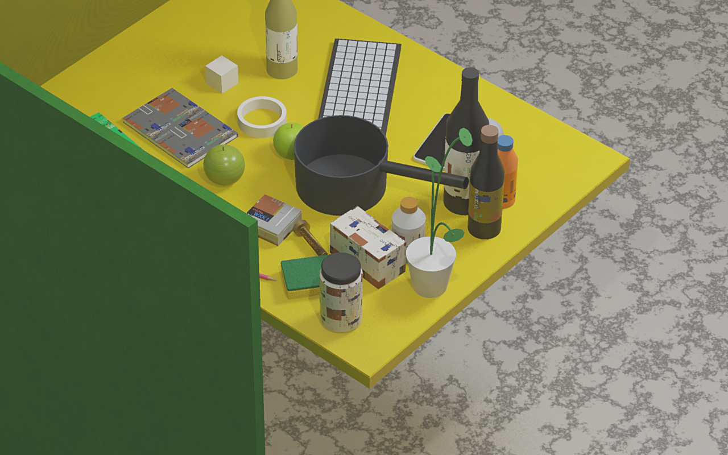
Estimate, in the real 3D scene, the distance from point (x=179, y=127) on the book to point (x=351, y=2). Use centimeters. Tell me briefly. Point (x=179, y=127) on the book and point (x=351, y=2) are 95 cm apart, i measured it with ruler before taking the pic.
Straight line: 95 cm.
